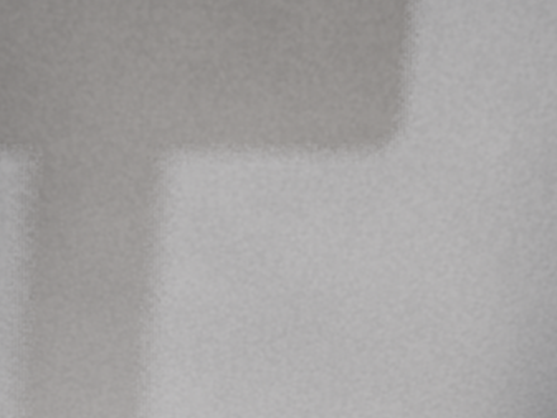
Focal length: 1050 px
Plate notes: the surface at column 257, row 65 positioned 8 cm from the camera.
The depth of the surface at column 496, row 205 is 9 cm.
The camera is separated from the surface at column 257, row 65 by 8 cm.
